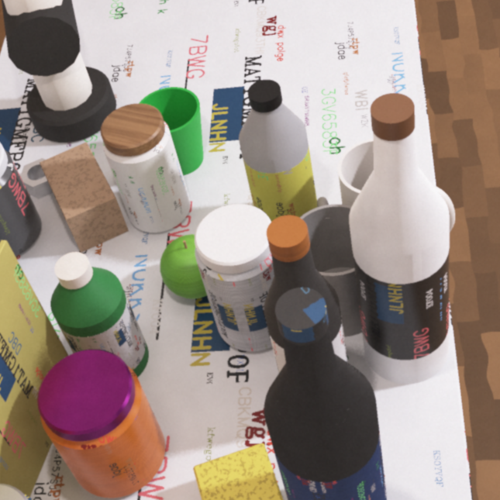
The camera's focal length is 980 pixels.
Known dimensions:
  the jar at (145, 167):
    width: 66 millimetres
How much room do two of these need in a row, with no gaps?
132 millimetres
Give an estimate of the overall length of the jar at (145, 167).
140 millimetres
